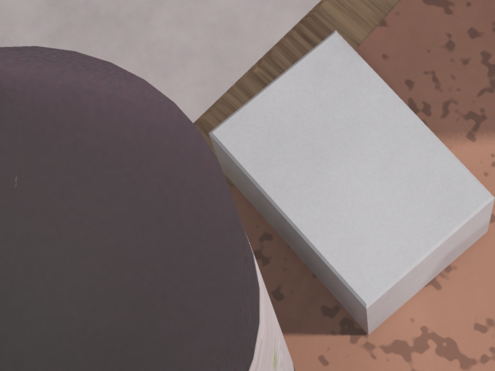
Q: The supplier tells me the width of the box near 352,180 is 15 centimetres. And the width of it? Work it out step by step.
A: Actual span = 15.0 cm, as given
Answer: 15.0 cm
